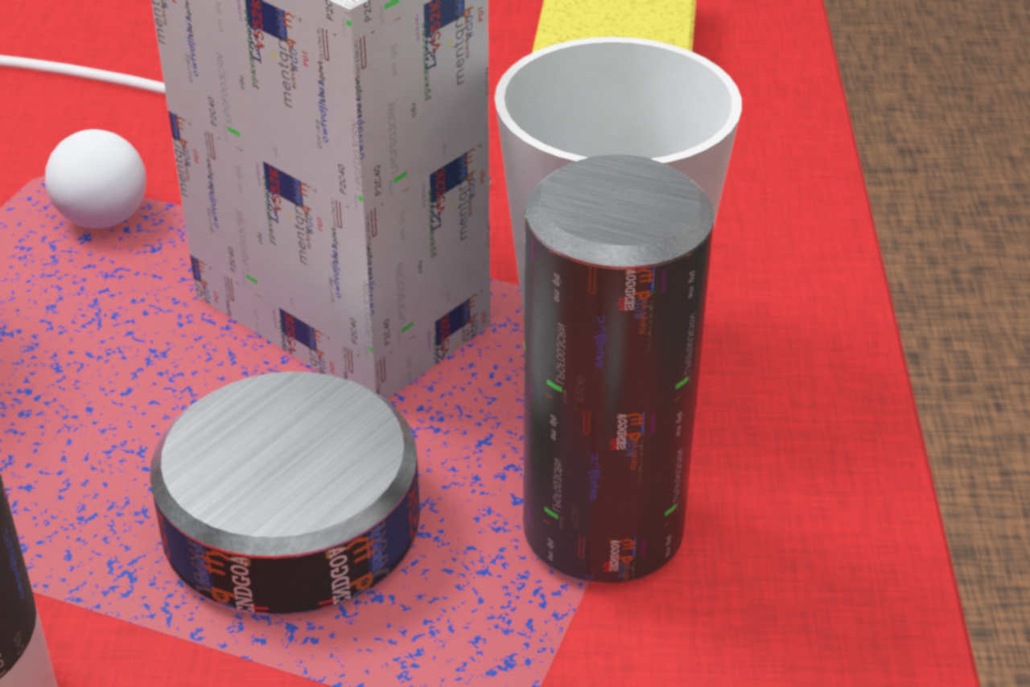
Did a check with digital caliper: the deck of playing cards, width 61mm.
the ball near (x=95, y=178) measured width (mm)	39
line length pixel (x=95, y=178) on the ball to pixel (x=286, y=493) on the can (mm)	204
